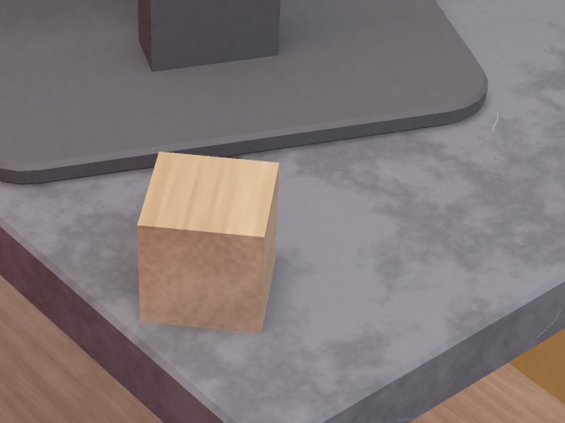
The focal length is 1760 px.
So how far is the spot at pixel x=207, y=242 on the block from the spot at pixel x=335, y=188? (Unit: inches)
4.1 inches.

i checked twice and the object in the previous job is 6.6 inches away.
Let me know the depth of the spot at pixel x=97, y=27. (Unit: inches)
30 inches.

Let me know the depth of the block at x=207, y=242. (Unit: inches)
23.6 inches.

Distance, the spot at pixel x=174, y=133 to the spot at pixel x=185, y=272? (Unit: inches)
4.2 inches.

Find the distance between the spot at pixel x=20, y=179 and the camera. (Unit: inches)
26.9 inches.

